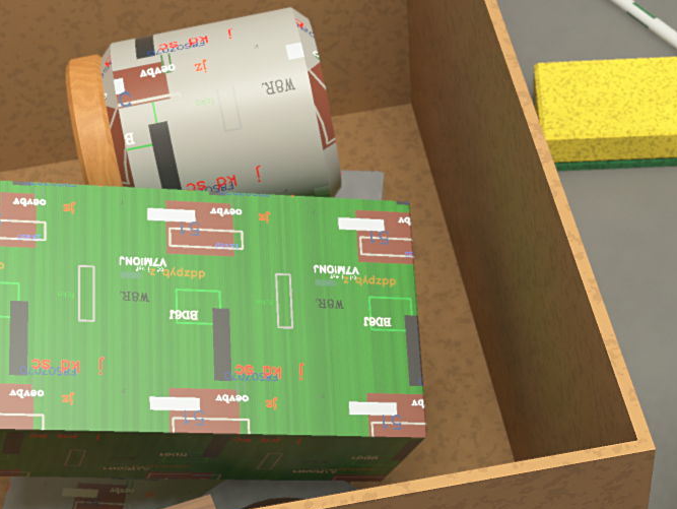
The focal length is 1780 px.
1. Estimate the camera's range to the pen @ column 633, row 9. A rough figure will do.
about 97cm
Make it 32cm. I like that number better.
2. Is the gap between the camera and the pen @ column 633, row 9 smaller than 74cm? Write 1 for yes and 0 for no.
0
